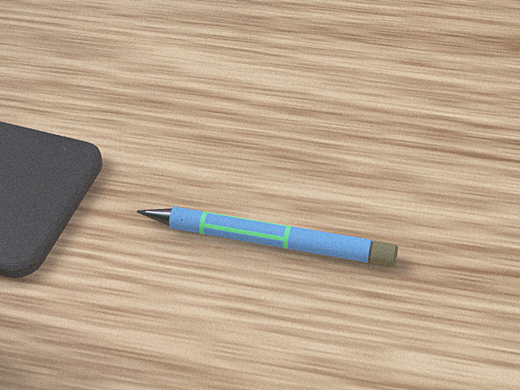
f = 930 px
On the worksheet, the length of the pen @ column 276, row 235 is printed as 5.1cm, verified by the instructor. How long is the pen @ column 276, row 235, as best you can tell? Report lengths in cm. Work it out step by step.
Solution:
Actual size ~ 5.1 cm (as stated)
So the length is 5.1 cm.
